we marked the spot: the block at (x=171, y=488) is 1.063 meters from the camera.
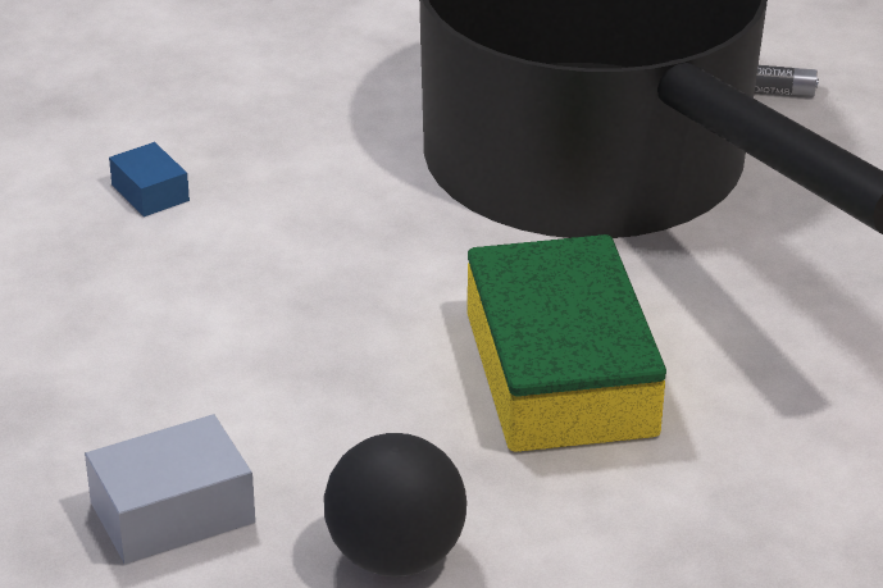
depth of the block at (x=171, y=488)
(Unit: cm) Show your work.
Depth ~ 106.3 cm (as stated)
No estimate is needed, so the answer is 106.3 cm.
